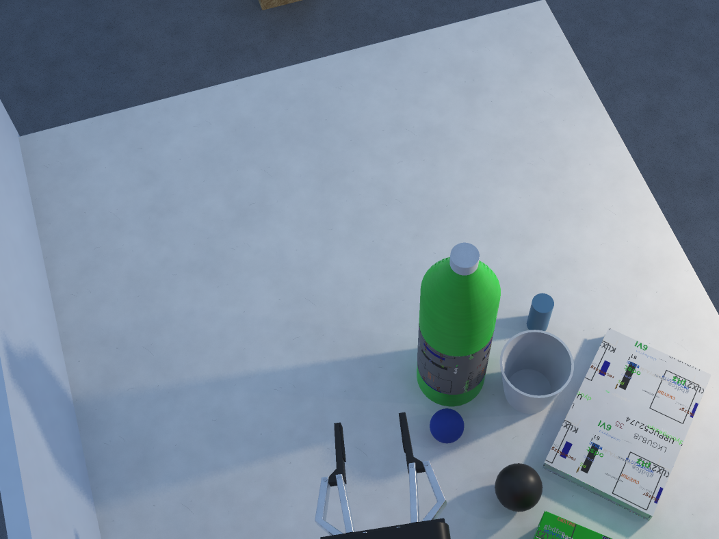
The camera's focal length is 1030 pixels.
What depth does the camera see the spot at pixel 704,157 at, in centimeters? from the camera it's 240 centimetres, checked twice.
240
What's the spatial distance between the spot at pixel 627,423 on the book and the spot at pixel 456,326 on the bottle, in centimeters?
30
